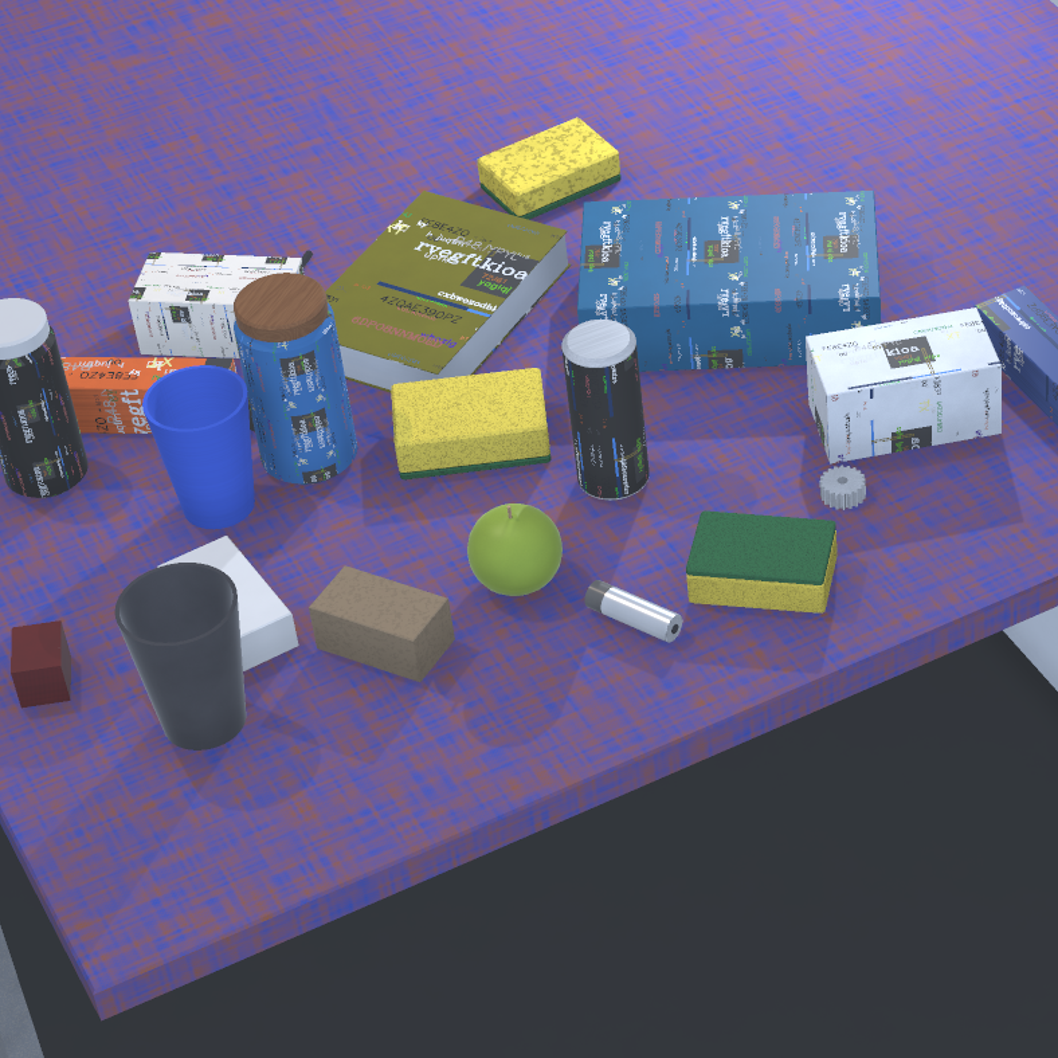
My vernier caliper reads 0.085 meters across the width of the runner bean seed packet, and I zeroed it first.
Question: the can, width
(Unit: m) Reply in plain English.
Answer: In reality, the can is 0.05 meters wide.

